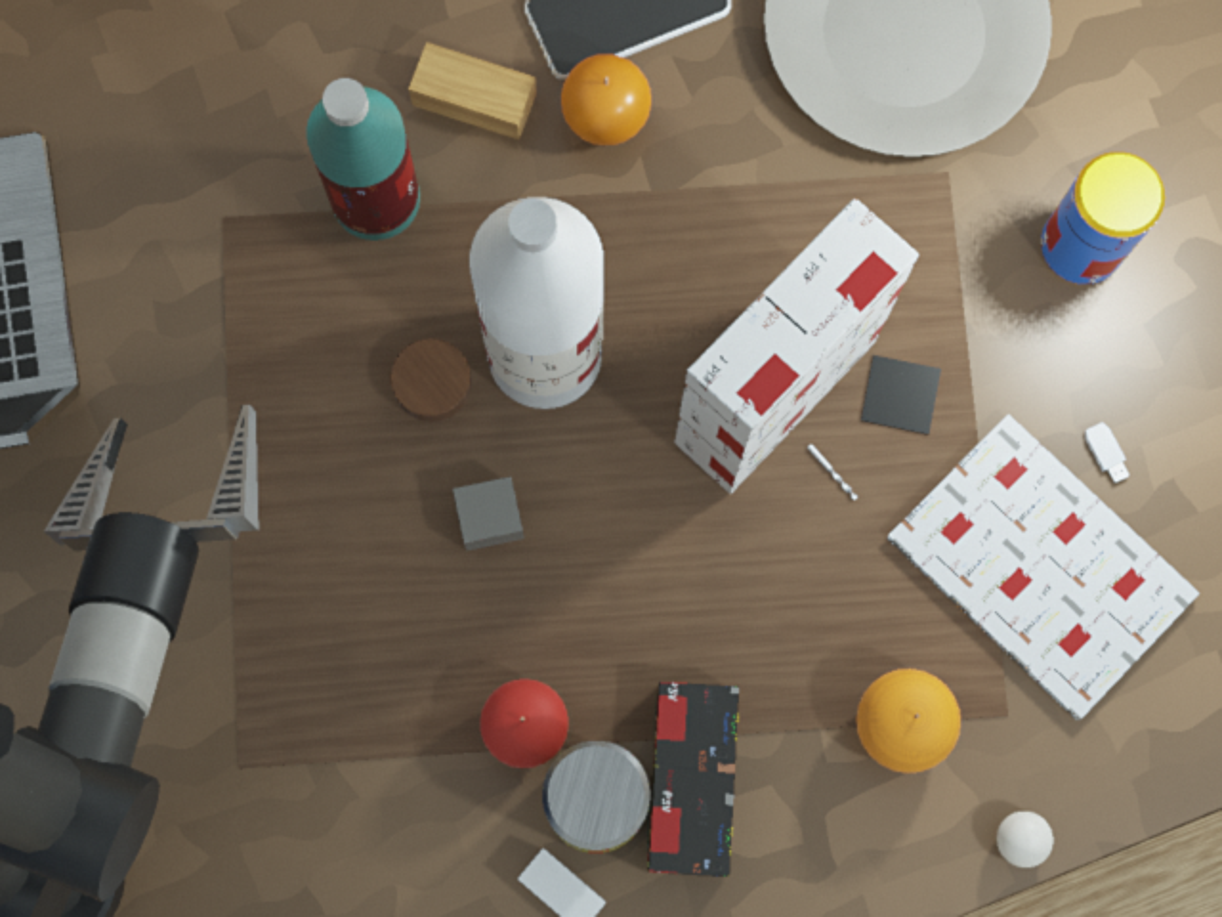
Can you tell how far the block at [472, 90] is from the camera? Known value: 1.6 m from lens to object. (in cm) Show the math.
Distance ≈ 160.0 cm (as stated)
Answer: 160.0 cm
